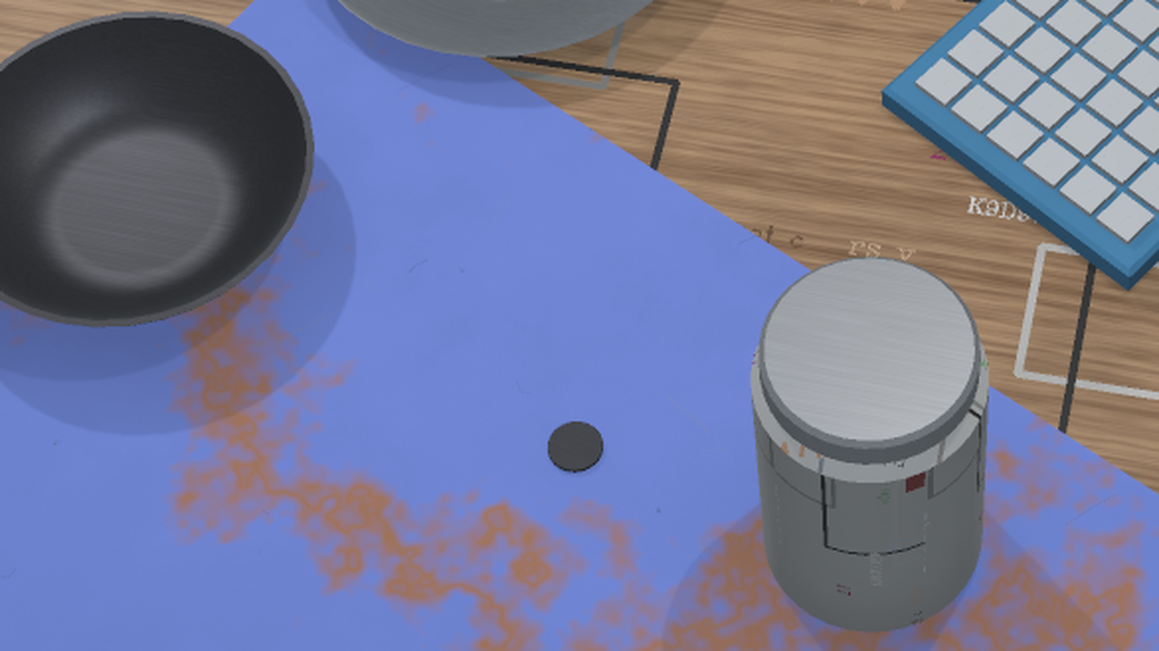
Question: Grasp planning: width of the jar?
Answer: About 78 millimetres across.

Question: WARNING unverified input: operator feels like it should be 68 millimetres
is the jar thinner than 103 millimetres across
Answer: yes

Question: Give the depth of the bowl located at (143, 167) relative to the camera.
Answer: Roughly 1302 millimetres.

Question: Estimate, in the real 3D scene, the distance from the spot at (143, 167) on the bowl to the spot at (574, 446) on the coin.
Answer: About 218 millimetres apart.

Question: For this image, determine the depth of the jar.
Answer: About 1078 millimetres from the camera.

